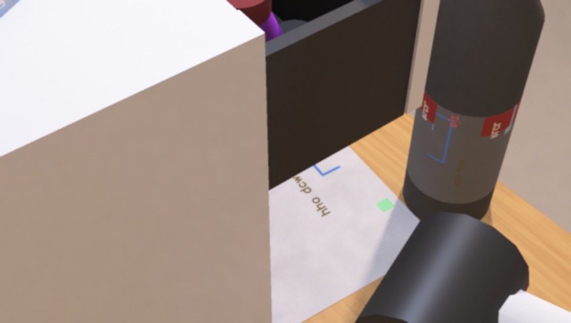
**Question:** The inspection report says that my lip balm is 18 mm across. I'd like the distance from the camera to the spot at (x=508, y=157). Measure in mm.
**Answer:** 1810 mm

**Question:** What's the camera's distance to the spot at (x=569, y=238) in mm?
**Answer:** 789 mm

